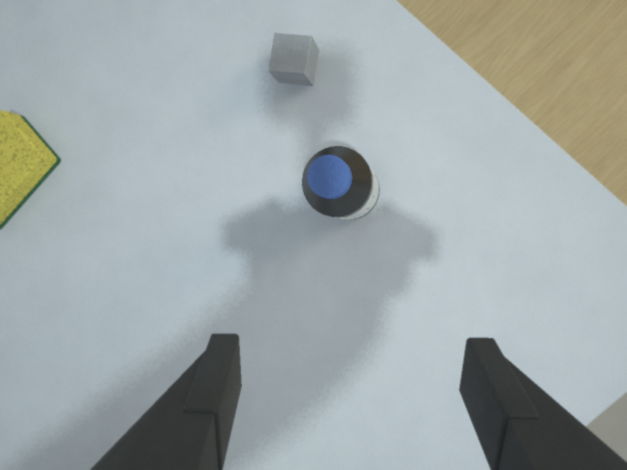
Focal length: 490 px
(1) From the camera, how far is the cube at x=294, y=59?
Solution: ~432 mm
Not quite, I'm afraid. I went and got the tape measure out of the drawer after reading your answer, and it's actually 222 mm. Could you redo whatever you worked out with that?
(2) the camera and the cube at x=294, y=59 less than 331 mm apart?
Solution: yes
